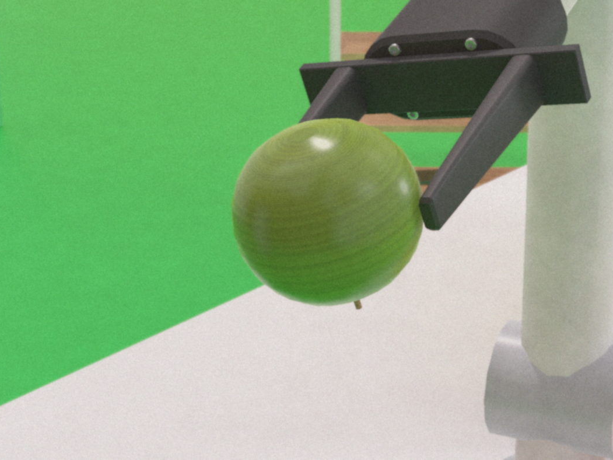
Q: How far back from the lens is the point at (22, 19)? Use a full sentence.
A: Along the camera's viewing axis, the point at (22, 19) is 5040 millimeters out.
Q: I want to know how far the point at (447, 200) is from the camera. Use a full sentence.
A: The camera sees the point at (447, 200) at a depth of 553 millimeters.
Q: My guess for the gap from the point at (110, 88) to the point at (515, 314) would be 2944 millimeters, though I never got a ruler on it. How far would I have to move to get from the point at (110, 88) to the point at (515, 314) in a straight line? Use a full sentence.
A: The Euclidean distance from the point at (110, 88) to the point at (515, 314) measures 3135 millimeters.
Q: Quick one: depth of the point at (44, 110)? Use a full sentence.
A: The z-distance from the camera to the point at (44, 110) is 4090 millimeters.
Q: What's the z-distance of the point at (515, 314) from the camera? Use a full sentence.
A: The point at (515, 314) is at a depth of 1262 millimeters.
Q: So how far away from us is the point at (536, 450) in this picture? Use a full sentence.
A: The camera sees the point at (536, 450) at a depth of 910 millimeters.
